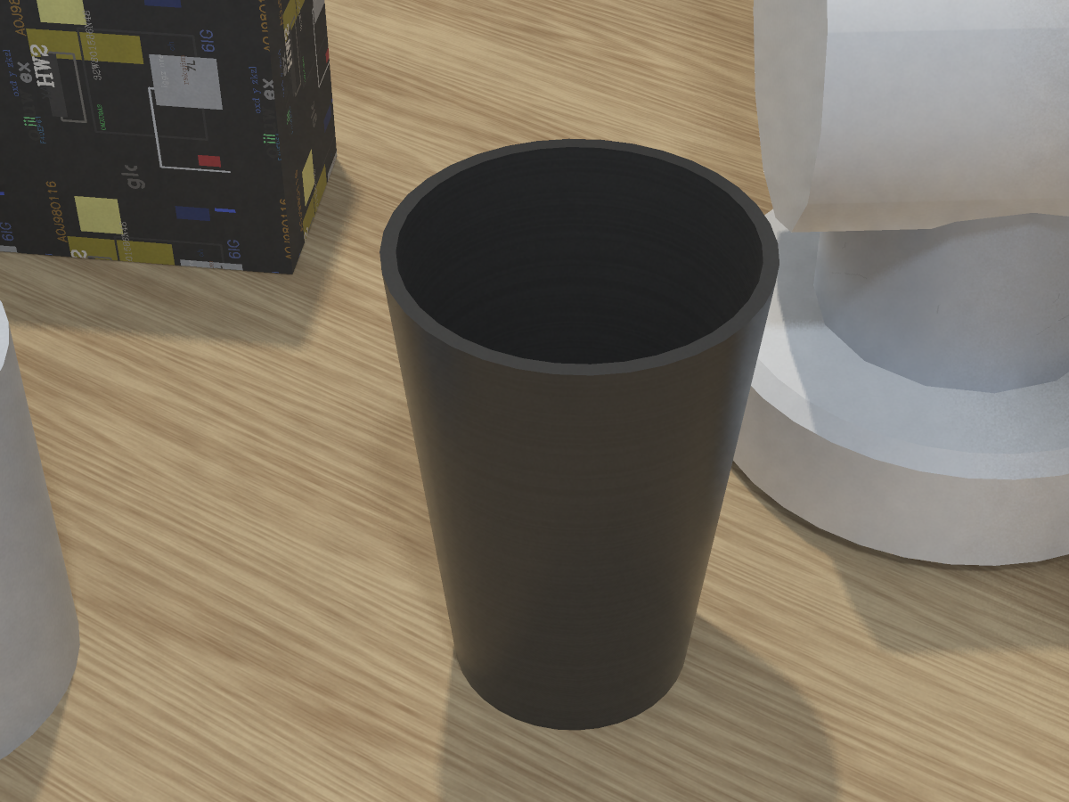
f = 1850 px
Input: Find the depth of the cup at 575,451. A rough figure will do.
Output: 0.33 metres
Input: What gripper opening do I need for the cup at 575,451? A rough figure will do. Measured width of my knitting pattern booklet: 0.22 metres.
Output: 0.06 metres
